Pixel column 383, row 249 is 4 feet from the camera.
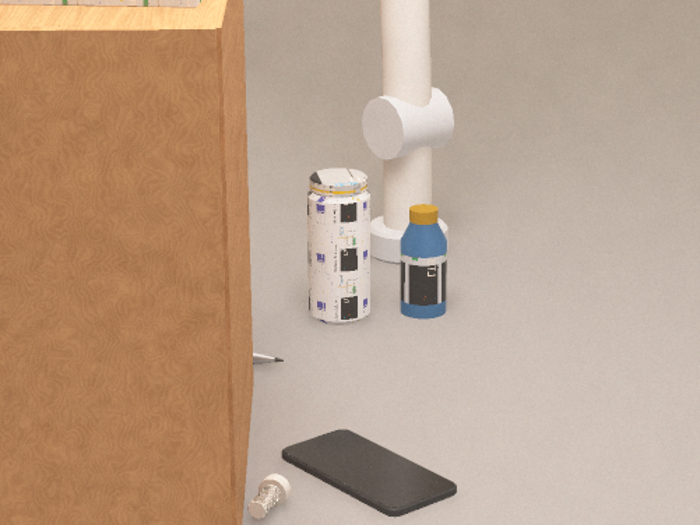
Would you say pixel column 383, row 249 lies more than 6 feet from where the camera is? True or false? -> False
